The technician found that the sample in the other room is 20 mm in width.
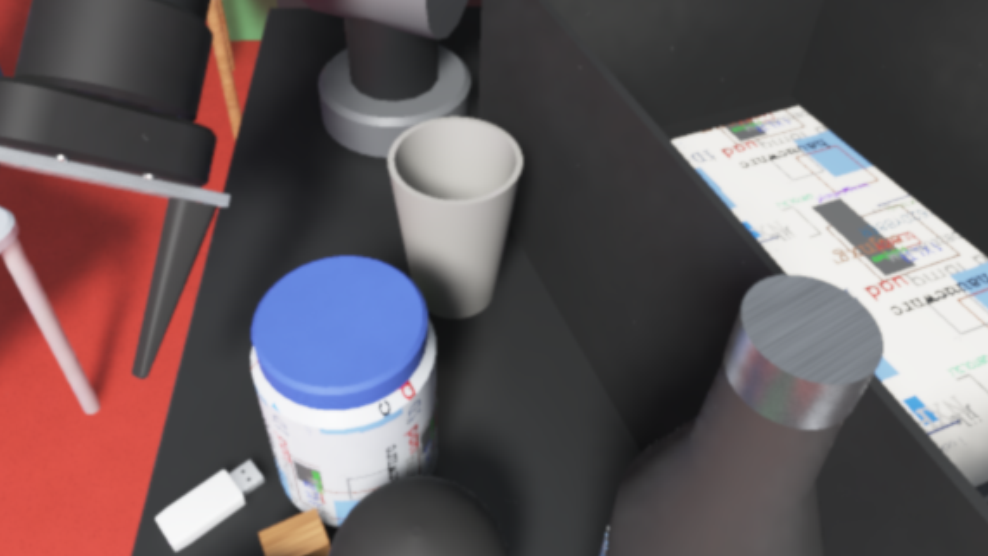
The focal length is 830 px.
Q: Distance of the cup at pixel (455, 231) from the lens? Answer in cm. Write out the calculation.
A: Physical size ≈ 5.8 cm
Edge pixels: (402, 227), (512, 205)
Apparent size = sqrt((512 - 402)^2 + (227 - 205)^2) = 112 px
Depth = focal length * physical size / apparent size = 830 * 5.8 / 112 = 43.0 cm
